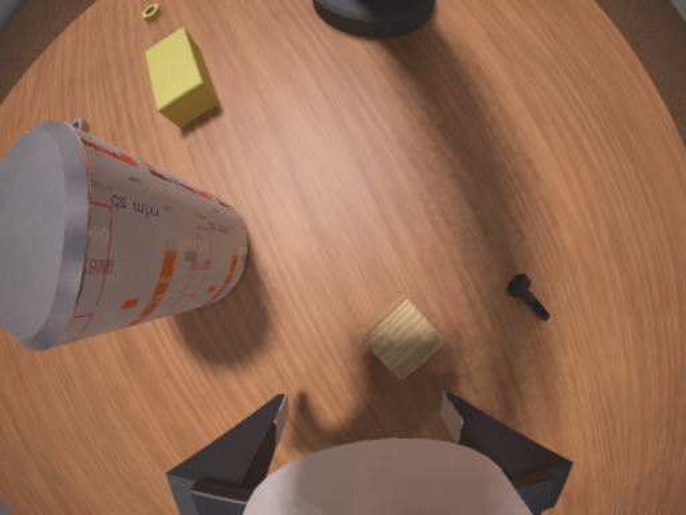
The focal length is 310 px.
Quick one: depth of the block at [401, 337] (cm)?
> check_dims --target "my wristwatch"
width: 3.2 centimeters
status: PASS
It's roughly 14 centimeters from the lens.
